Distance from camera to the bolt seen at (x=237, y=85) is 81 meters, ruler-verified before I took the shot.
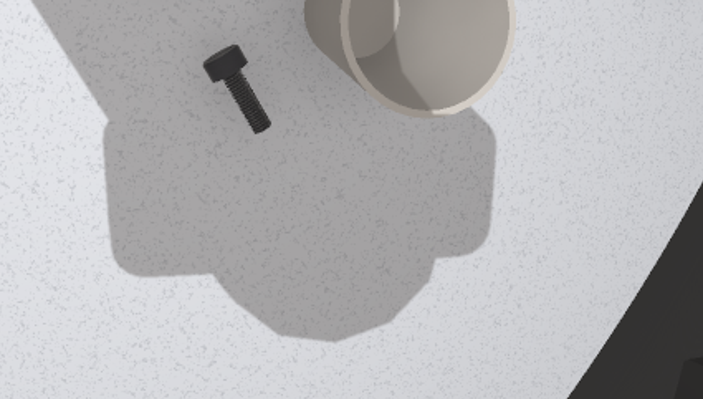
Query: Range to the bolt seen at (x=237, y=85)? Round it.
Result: About 0.32 meters, going by the photo. Is 81 meters a typo?
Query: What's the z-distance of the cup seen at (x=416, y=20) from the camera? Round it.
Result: roughly 0.33 meters
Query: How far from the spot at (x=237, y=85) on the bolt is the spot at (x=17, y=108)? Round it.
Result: roughly 0.1 meters
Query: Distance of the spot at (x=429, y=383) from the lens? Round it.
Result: roughly 0.42 meters
